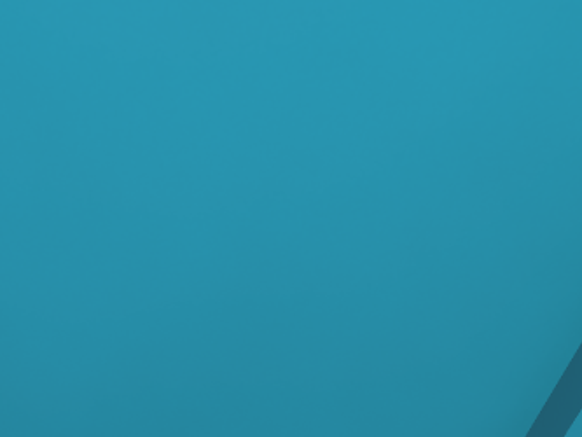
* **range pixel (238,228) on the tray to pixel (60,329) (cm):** 3.7
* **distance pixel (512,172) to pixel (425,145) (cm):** 1.5
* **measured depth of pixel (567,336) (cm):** 13.9
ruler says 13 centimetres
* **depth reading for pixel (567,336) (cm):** 13
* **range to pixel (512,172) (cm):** 11.4
